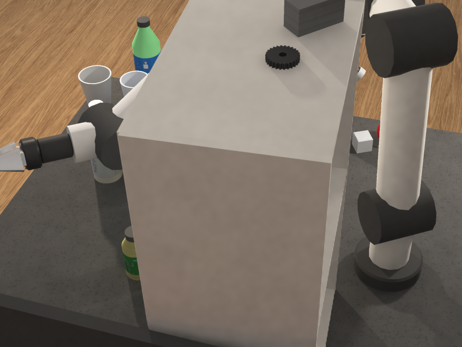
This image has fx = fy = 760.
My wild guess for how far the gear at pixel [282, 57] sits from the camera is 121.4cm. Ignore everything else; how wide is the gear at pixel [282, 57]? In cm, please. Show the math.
Depth ~ 89.3 cm
Endpoints: (265, 57), (299, 57)
Apparent span = 299 - 265 = 34 px
Actual span = depth * apparent span / focal length = 89.3 * 34 / 760 = 4.0 cm
